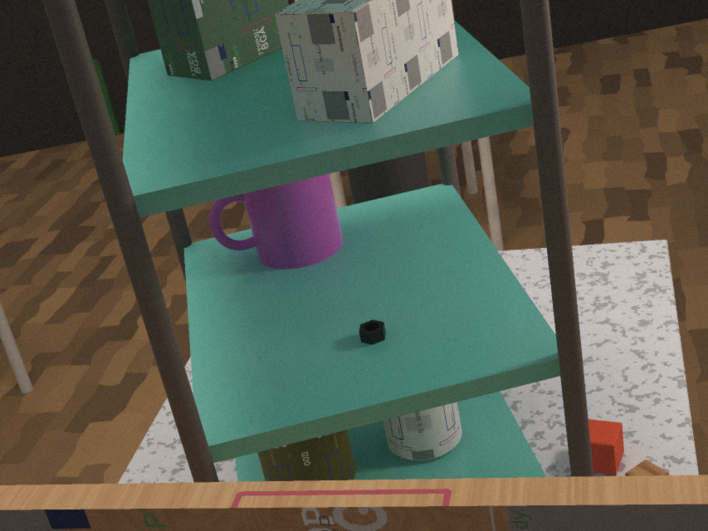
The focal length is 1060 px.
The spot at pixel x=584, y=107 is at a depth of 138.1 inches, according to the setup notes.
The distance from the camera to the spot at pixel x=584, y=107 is 138.1 inches.
